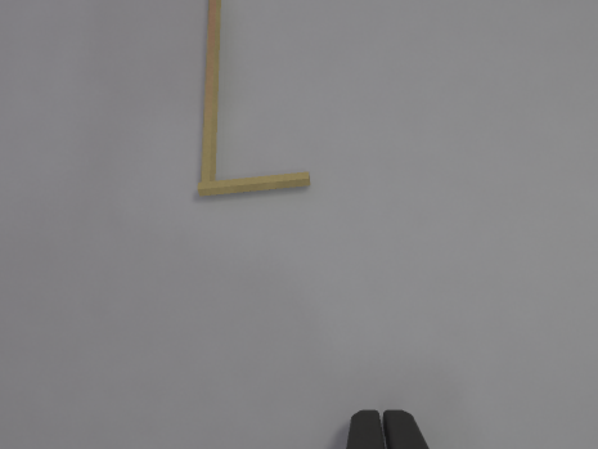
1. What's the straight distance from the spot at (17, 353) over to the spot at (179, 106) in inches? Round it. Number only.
3
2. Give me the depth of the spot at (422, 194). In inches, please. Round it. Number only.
5
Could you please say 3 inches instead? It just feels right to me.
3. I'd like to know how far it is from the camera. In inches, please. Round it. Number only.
5
